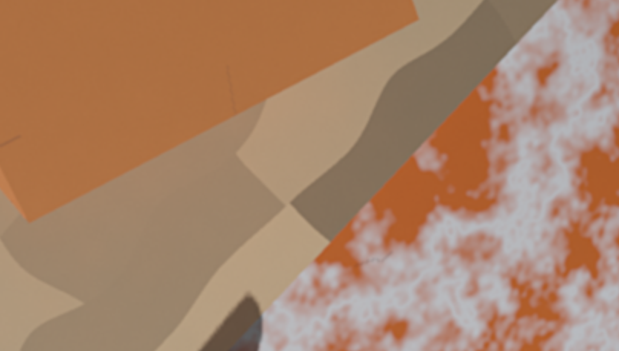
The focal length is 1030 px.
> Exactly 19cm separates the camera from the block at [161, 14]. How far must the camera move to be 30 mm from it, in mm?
160 mm
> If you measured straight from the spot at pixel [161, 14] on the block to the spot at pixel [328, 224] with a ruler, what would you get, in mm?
92 mm
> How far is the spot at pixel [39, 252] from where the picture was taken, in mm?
234 mm
